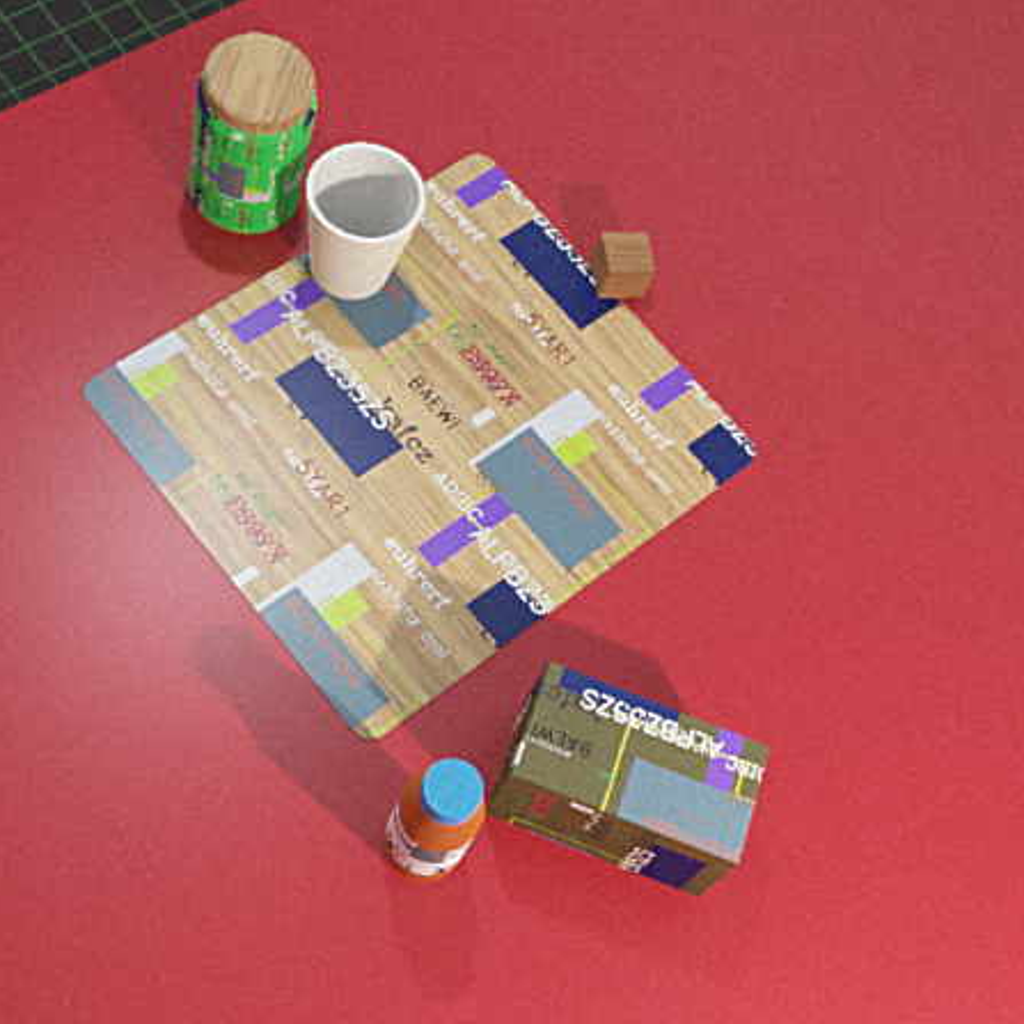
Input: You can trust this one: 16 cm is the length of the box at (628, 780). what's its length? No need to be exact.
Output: The longest visible dimension of the box at (628, 780) is 16 cm.
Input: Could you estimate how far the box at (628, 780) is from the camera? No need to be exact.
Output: The camera is separated from the box at (628, 780) by 120 cm.
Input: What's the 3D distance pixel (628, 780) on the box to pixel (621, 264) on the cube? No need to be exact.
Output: The direct distance between pixel (628, 780) on the box and pixel (621, 264) on the cube works out to 43 cm.
